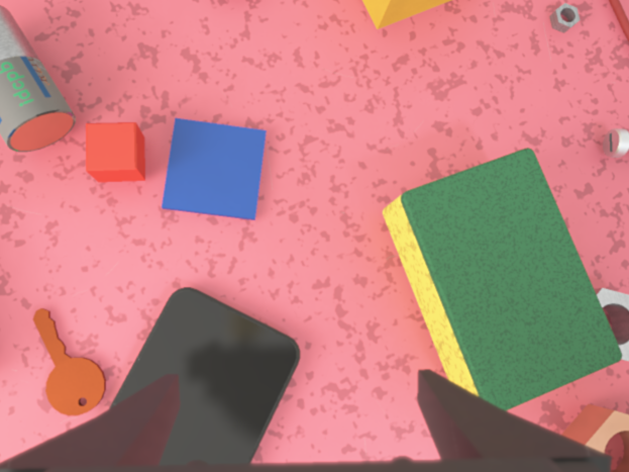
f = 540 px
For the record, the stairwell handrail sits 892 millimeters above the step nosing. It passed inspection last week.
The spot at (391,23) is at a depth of 295 millimeters.
